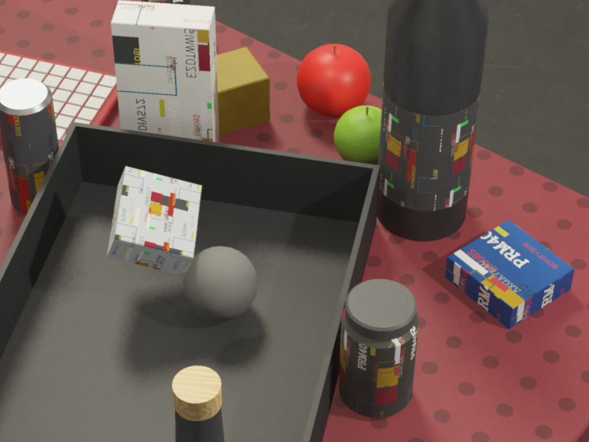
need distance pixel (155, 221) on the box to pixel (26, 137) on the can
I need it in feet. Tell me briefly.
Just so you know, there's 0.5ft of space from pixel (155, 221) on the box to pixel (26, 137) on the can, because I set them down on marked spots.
I get 0.5ft.
